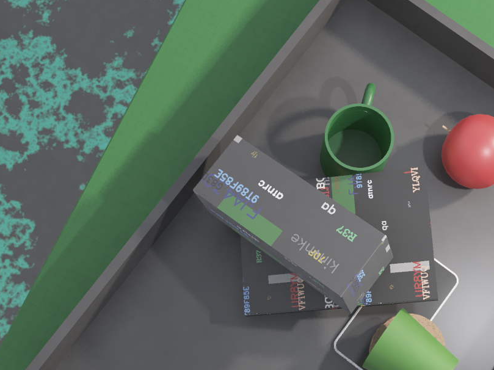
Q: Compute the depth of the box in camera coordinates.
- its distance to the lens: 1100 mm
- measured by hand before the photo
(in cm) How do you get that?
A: Depth ≈ 110.0 cm, as given
Answer: 110.0 cm
